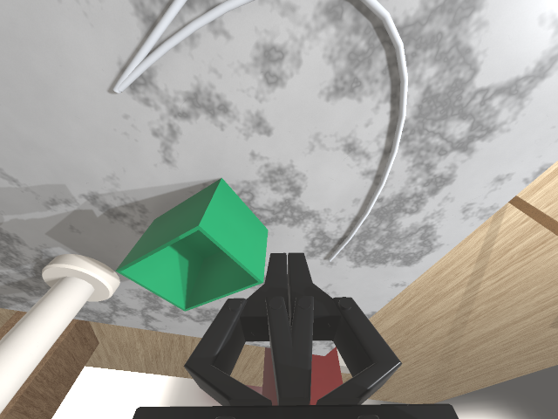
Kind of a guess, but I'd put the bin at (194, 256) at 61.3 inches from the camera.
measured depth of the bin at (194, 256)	10.8 inches
